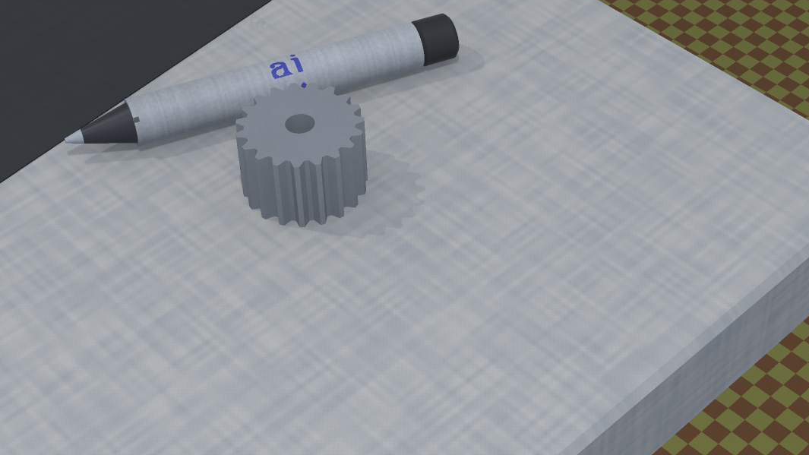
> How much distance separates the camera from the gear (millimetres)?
383
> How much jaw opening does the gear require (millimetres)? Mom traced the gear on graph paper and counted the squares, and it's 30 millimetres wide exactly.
30
